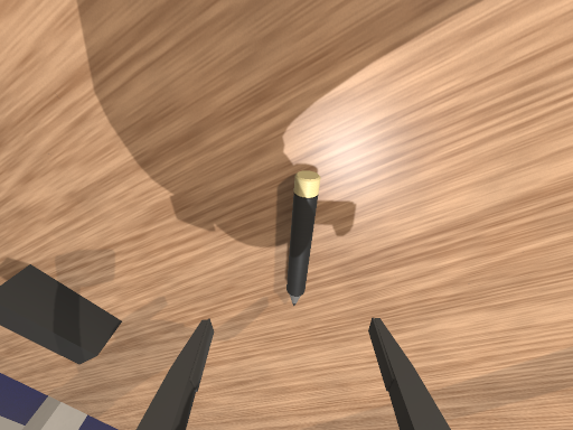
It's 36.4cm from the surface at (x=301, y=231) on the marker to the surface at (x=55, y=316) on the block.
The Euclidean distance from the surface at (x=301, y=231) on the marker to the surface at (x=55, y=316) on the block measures 36.4cm.
